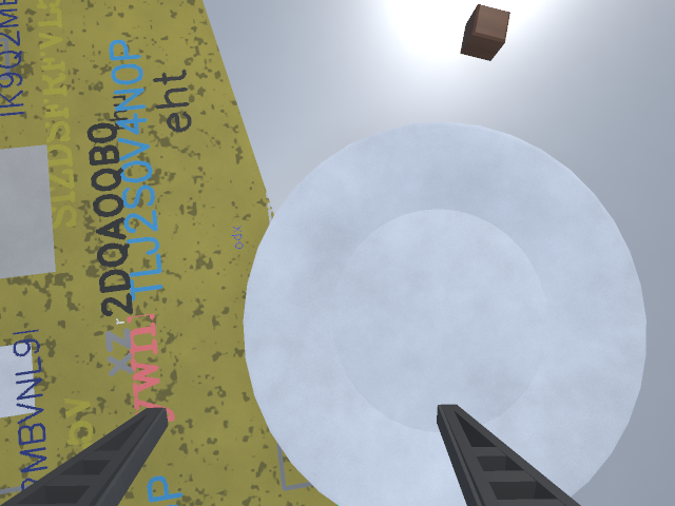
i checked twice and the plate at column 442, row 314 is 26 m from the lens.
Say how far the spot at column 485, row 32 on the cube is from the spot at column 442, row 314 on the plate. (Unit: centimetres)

Close to 19.8 cm.

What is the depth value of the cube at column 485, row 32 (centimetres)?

Estimated at 26.3 cm.

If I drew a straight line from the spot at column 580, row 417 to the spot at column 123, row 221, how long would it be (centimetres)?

Looks like 33.2 cm.

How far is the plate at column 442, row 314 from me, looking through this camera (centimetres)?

I think there's been a mix-up: it looks like 26.2 cm, not 26 m.

